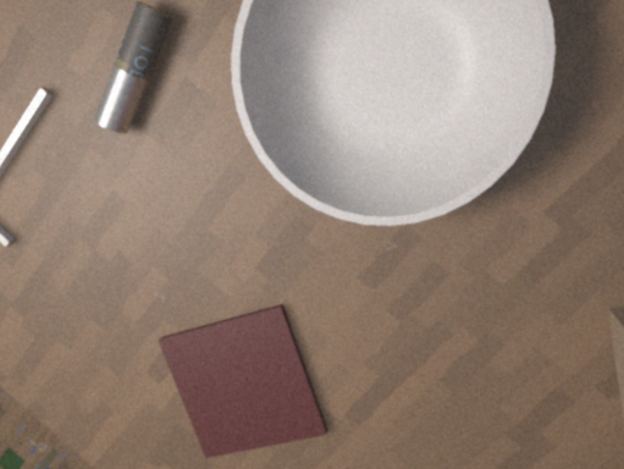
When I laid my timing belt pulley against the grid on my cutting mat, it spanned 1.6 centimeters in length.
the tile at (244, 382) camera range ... 25.1 centimeters
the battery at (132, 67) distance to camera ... 22.2 centimeters
